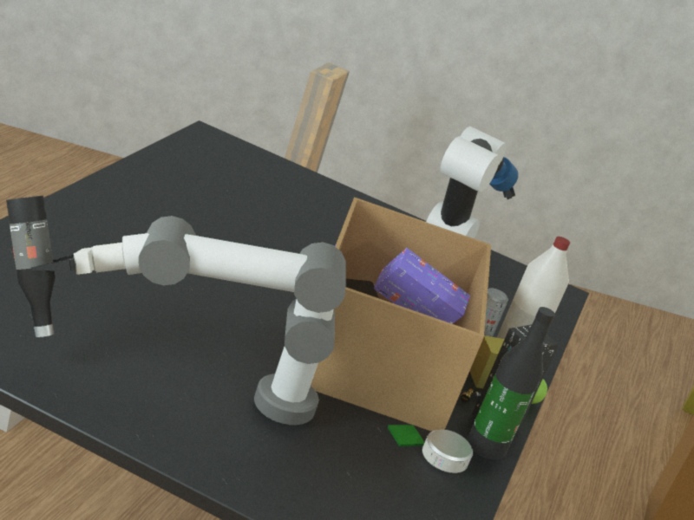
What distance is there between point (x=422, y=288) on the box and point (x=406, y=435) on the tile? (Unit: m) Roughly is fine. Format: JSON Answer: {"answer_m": 0.3}
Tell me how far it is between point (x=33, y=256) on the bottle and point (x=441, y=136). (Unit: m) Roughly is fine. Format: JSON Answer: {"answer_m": 3.1}
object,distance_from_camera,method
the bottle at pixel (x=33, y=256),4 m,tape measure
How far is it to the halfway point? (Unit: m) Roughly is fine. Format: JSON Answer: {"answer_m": 2}
